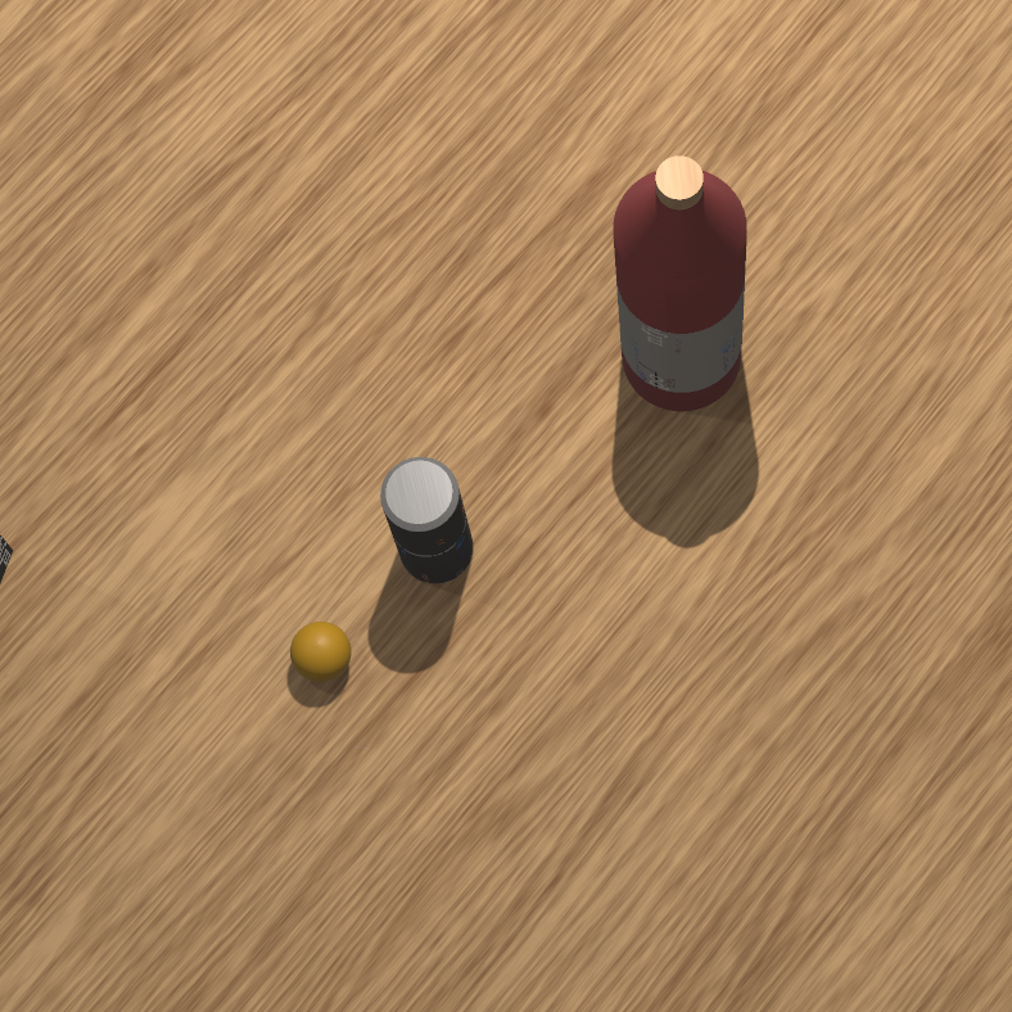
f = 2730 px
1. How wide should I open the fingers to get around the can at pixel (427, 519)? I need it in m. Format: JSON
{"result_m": 0.05}
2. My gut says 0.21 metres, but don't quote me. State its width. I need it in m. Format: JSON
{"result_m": 0.05}
